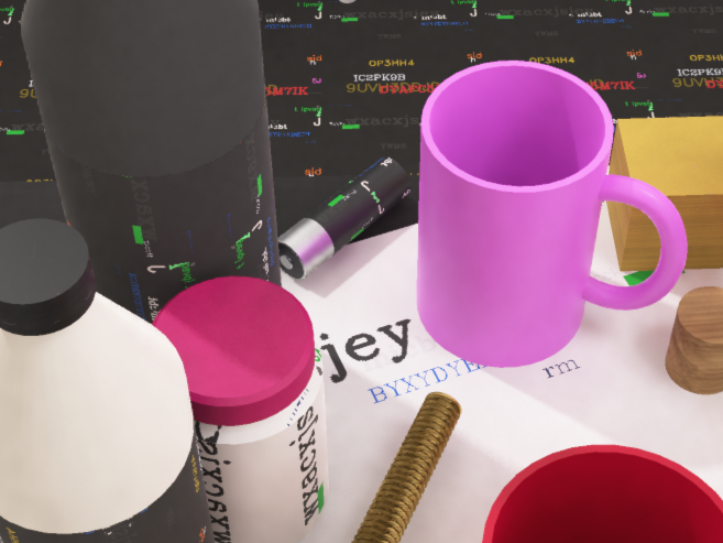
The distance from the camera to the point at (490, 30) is 2.09 meters.
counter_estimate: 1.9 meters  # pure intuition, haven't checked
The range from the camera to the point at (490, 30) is 2.09 meters.
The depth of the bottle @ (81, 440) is 0.394 meters.
